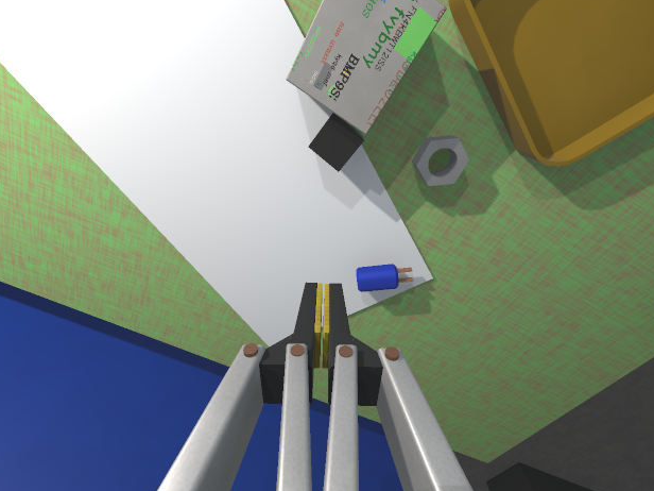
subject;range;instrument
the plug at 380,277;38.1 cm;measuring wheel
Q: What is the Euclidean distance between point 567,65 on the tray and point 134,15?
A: It comes to 43.9 cm.
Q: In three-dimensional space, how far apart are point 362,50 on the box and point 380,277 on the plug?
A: It comes to 25.4 cm.
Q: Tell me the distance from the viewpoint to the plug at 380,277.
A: It's 38.1 cm, as stated.
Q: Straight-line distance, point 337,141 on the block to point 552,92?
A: It comes to 23.2 cm.
